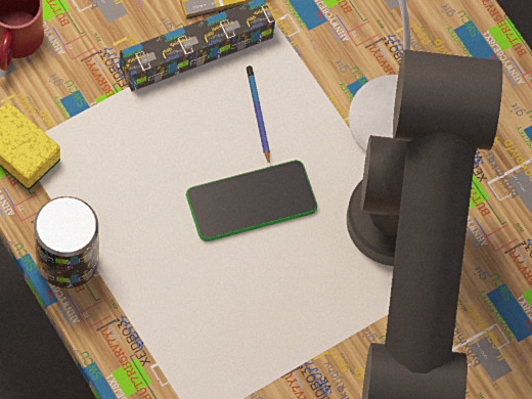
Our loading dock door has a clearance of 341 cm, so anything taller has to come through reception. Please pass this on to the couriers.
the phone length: 15 cm
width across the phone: 7 cm
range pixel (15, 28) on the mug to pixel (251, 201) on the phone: 35 cm
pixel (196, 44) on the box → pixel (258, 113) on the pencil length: 11 cm
